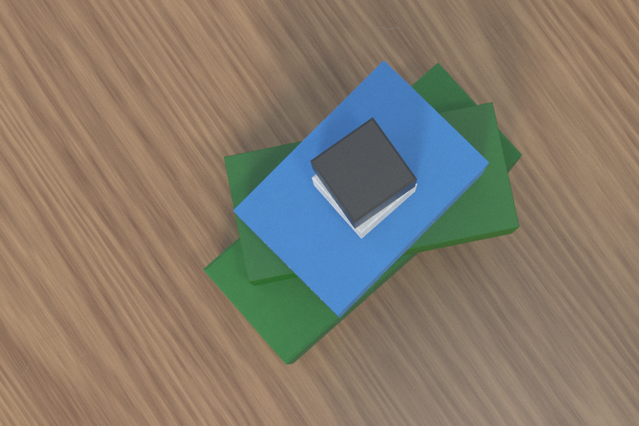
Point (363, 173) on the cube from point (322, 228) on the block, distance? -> 64 mm
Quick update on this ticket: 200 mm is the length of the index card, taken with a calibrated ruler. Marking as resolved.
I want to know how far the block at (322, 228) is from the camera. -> Approximately 671 mm.
